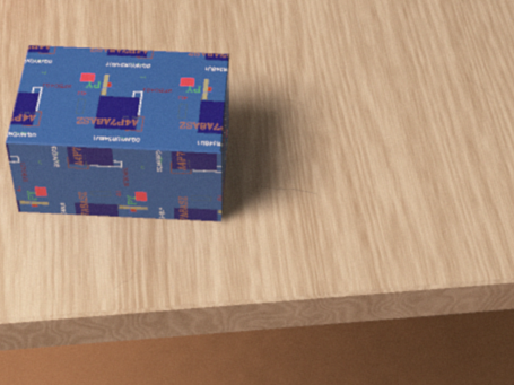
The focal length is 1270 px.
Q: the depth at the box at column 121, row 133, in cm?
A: Depth: 68.2 centimetres.
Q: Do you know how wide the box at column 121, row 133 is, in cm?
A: It measures about 11.9 centimetres.
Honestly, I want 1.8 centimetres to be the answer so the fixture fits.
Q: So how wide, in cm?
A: Around 11.9 centimetres across.
